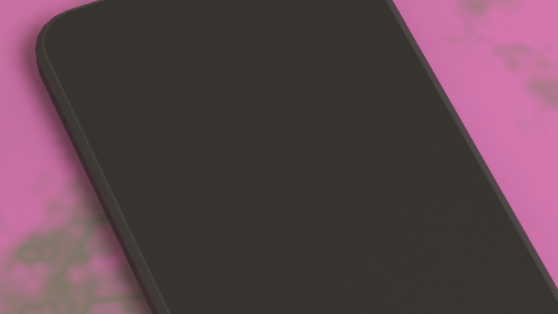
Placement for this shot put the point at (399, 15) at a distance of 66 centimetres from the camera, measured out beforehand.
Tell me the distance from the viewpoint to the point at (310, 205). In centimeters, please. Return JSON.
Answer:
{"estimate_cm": 62.9}
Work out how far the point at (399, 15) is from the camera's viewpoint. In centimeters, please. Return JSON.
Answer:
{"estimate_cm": 66}
